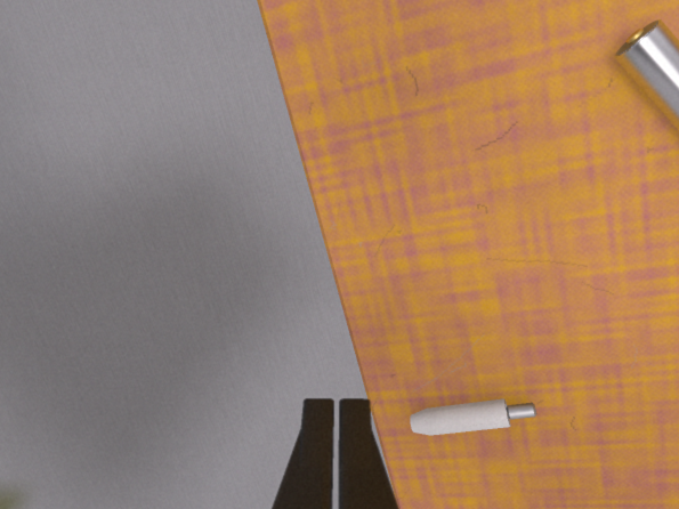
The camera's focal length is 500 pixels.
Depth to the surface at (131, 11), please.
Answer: It's about 988 mm away.
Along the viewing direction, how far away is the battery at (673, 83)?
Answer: Its depth is about 139 mm.
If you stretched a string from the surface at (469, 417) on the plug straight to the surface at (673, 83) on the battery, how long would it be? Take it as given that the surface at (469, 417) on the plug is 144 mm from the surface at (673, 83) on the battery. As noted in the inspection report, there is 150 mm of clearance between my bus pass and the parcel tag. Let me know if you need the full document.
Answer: 144 mm, going by the figure you gave.
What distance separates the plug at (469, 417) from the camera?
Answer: Depth: 211 mm.
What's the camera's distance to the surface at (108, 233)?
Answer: The camera is 1263 mm from the surface at (108, 233).
